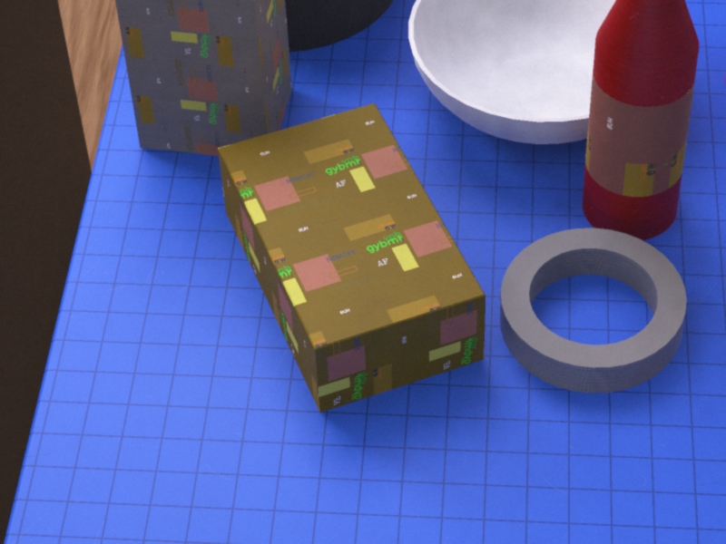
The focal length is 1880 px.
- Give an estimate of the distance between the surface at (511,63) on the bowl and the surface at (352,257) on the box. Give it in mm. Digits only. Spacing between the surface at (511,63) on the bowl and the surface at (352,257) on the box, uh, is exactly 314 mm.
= 314
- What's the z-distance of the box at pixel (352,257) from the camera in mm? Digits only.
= 1351
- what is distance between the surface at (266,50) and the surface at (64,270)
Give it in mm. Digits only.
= 1464
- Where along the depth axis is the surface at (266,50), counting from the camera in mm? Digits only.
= 1457
